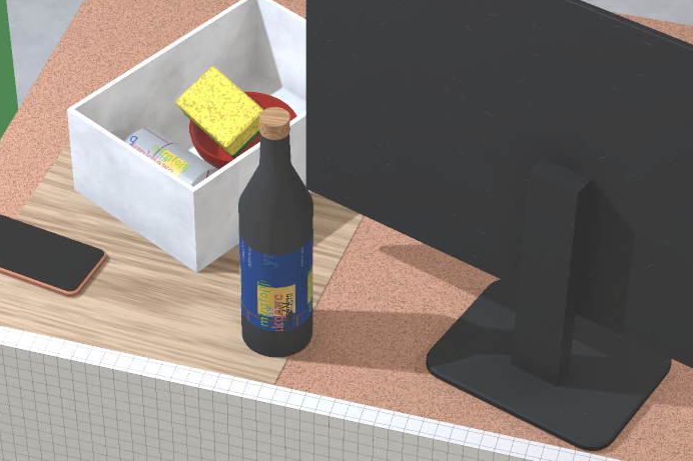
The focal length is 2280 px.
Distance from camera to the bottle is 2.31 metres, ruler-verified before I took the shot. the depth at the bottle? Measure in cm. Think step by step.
Depth = 231.0 cm (your figure)
There's nothing to calculate: the depth is 231.0 cm.
